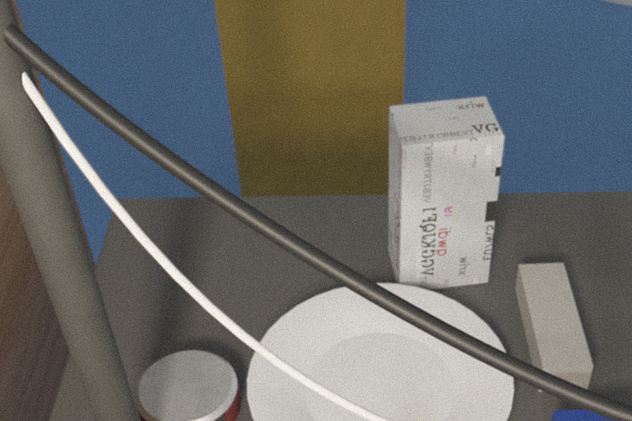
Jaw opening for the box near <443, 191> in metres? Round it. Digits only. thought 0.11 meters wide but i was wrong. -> 0.1
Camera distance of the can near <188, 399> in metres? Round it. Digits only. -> 0.74
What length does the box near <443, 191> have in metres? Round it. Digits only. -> 0.18
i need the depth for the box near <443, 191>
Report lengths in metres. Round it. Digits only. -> 0.79
